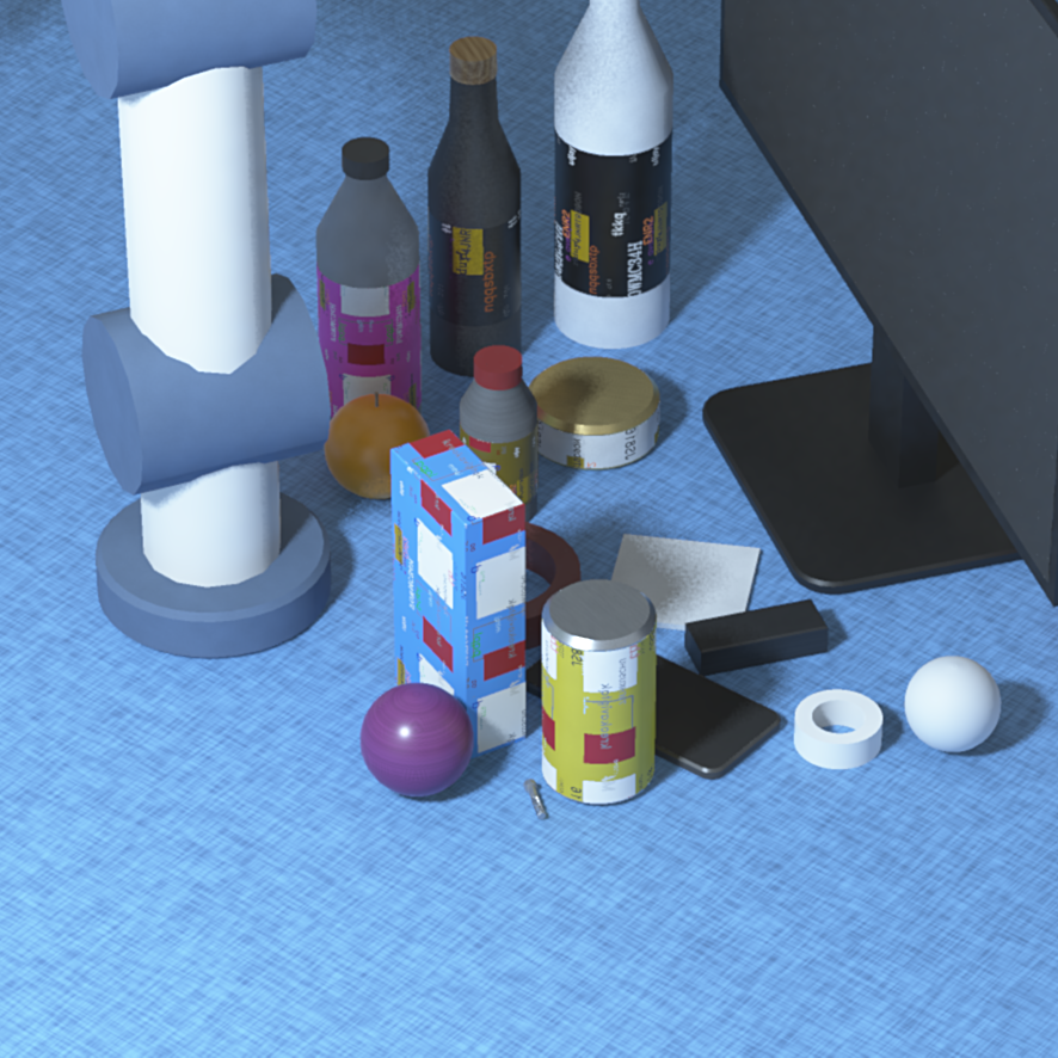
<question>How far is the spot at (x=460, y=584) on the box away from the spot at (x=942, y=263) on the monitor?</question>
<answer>It's about 0.35 m.</answer>
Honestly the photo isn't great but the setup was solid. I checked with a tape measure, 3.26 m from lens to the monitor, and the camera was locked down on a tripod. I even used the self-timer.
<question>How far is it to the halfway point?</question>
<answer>That would be 1.63 m.</answer>
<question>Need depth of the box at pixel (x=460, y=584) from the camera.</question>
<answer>The depth is 3.18 m.</answer>
